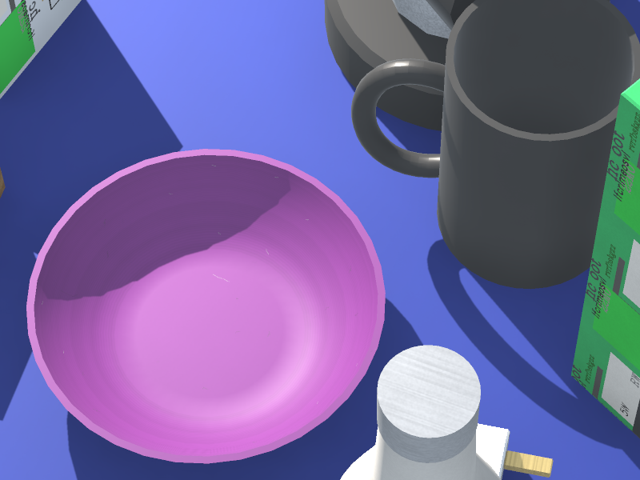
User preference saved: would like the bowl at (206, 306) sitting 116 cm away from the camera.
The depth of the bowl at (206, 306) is 93 cm.
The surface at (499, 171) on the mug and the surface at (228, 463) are 16 cm apart.
